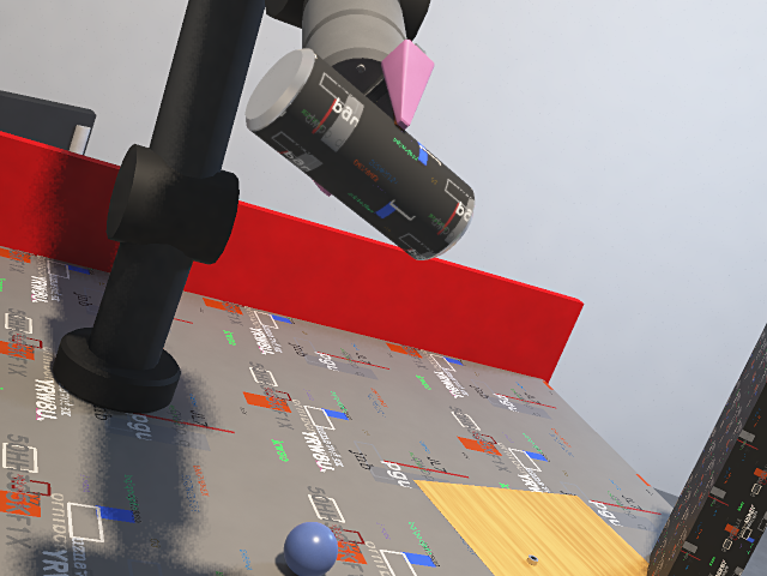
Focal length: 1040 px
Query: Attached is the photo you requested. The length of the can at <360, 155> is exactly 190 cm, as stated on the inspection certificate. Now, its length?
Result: That 190 cm doesn't fit this picture. I'd estimate 13.9 cm.
